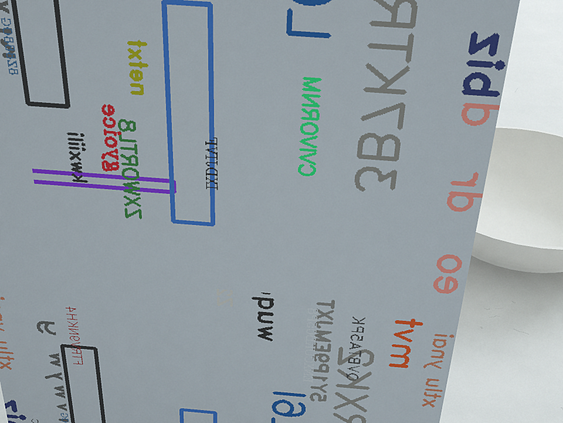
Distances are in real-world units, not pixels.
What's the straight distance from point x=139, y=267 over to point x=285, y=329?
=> 6.2 centimeters.
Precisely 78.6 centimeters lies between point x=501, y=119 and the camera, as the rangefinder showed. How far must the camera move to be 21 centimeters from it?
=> 57.6 centimeters.
